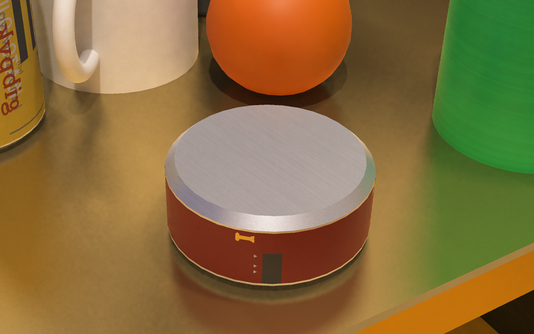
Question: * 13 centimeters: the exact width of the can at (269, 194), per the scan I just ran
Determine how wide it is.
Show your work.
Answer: True size = 13.0 cm (as stated)
So the width is 13.0 cm.
